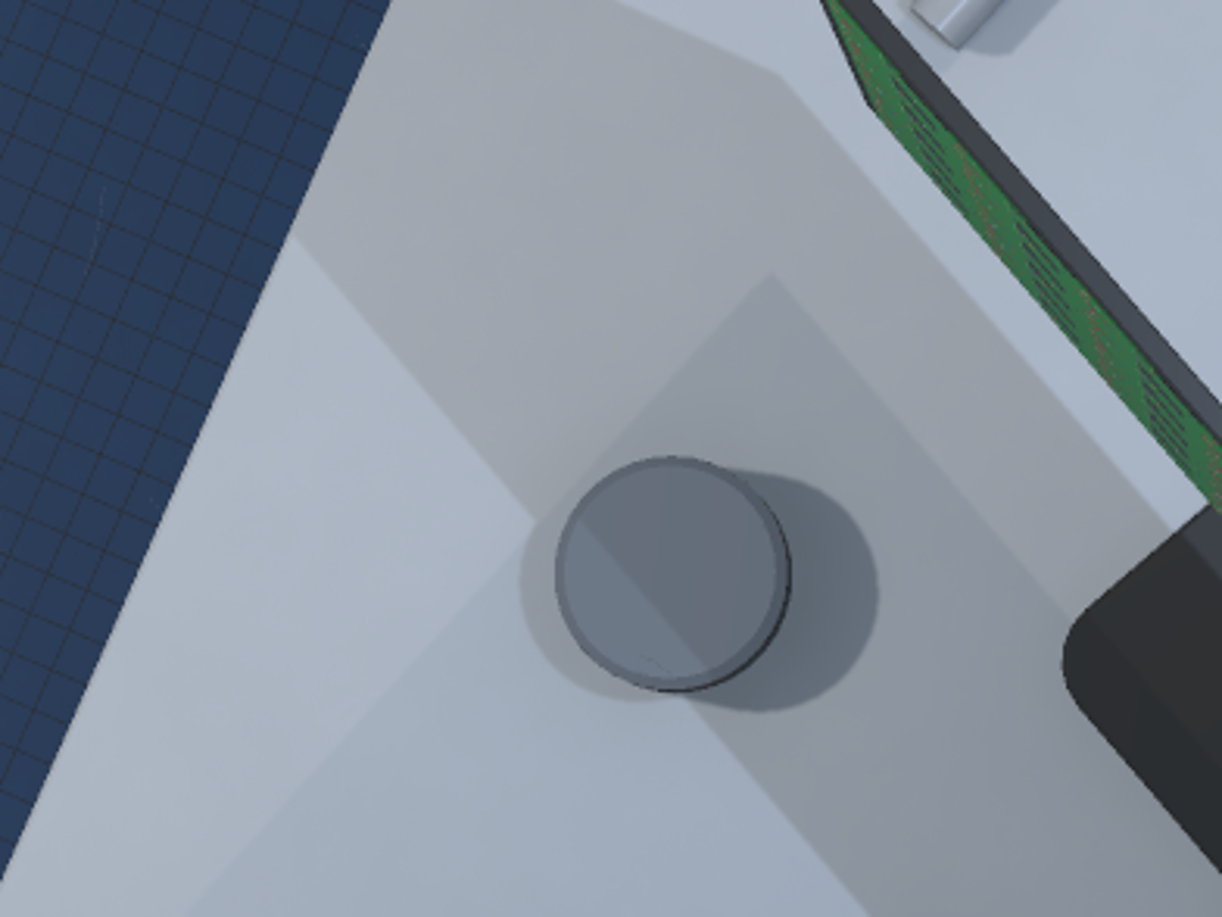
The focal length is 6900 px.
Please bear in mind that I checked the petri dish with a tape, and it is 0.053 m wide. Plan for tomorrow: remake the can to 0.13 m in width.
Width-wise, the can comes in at 0.09 m.
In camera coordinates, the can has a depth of 2.5 m.
